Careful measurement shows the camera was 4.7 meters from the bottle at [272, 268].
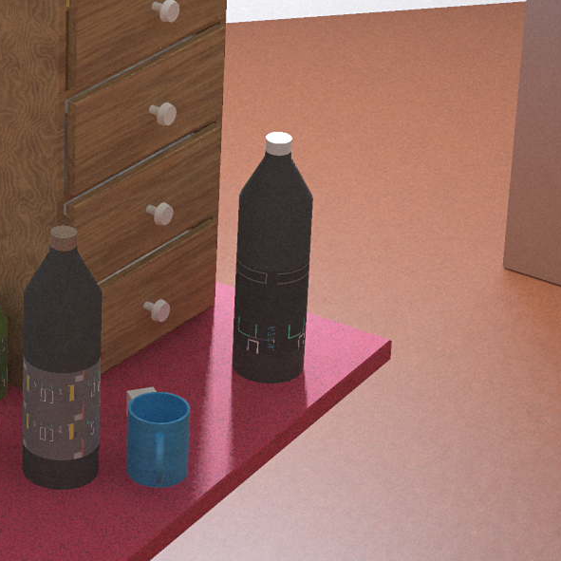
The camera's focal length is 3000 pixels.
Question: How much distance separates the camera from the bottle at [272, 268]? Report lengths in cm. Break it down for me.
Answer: Depth = 470.0 cm, as given
No estimate is needed, so the answer is 470.0 cm.
